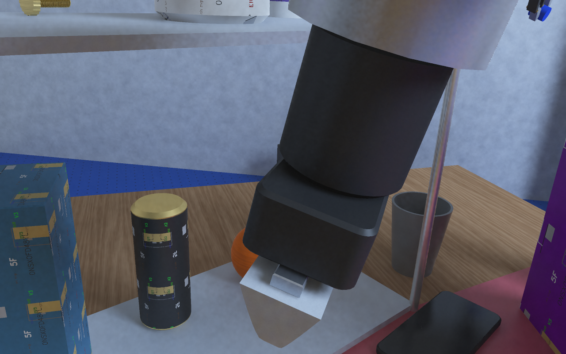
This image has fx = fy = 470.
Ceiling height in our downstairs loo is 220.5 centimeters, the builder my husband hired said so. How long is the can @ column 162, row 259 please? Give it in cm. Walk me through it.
Distance ≈ 46.7 cm
Edges: (157, 193), (169, 329)
Size in the image = √((169 − 157)² + (329 − 193)²) = 137 px
Real size = distance × size in the image / focal length = 46.7 × 137 / 470 = 13.6 cm
